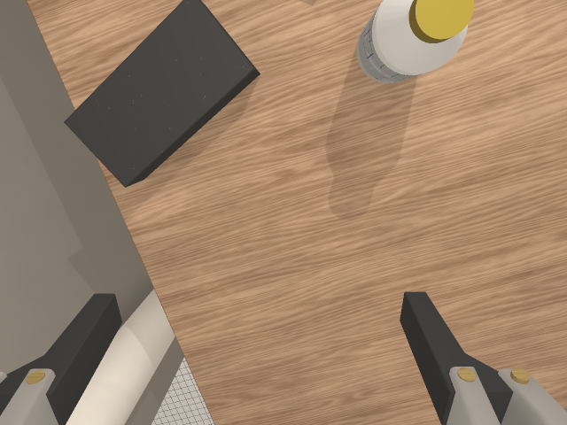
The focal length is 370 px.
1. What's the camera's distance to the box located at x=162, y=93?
The range from the camera to the box located at x=162, y=93 is 300 millimetres.
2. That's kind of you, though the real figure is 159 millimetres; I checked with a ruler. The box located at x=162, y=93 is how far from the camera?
The scene depth at the box located at x=162, y=93 is 159 millimetres.
